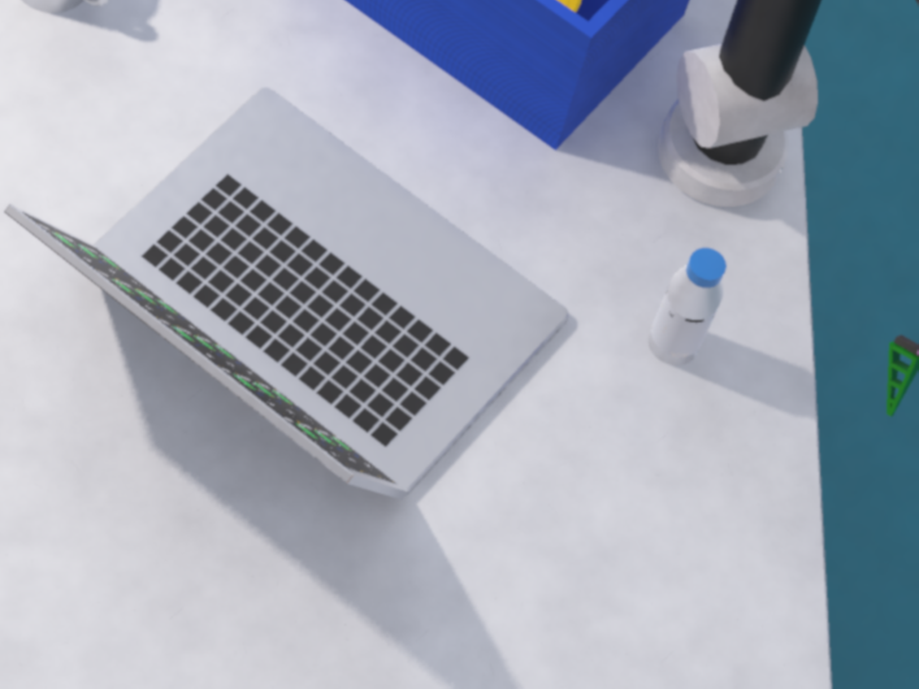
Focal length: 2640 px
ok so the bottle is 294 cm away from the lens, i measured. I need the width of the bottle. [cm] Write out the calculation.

Depth = 294.0 cm (from the question)
Endpoints: (664, 295), (713, 316)
Apparent size = √((713 - 664)² + (316 - 295)²) = 53 px
True size = depth × apparent size / focal length = 294.0 × 53 / 2640 = 5.9 cm
